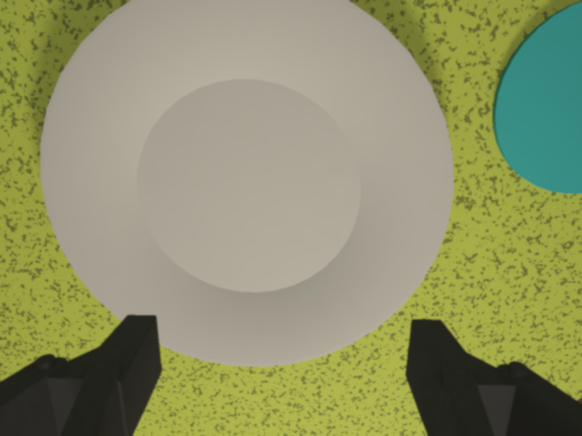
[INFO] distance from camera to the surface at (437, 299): 26.2 centimetres.
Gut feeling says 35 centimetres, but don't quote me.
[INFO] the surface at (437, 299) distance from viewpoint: 26.2 centimetres.
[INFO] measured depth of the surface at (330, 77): 20.8 centimetres.
